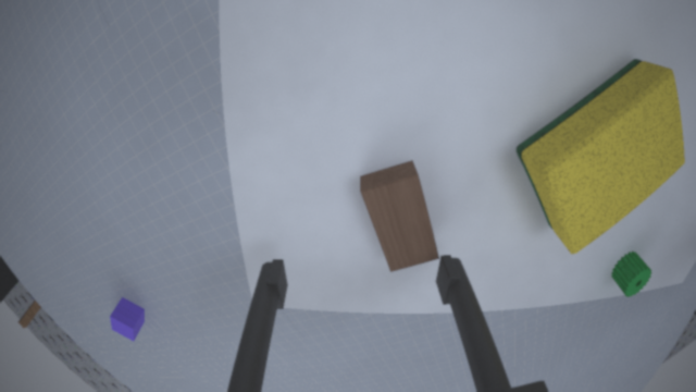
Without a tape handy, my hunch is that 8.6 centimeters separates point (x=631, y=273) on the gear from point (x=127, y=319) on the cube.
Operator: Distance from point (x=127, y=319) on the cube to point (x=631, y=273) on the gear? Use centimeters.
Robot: I'd say 39.7 centimeters.
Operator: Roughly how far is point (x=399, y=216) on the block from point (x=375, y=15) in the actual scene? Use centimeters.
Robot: I get 9 centimeters.
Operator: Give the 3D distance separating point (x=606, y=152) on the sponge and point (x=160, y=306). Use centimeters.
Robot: Somewhere around 30.9 centimeters.
